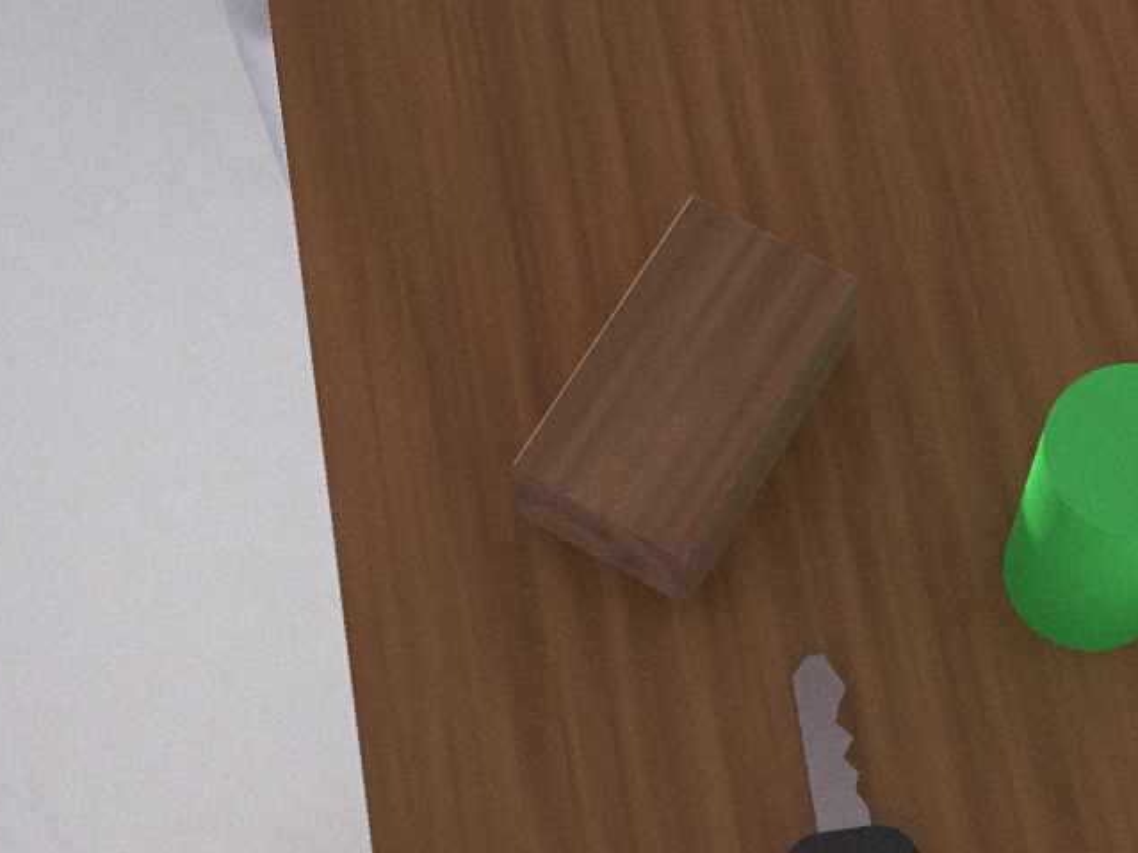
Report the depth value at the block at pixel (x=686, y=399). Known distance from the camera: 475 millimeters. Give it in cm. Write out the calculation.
Depth = 47.5 cm (your figure)
Answer: 47.5 cm
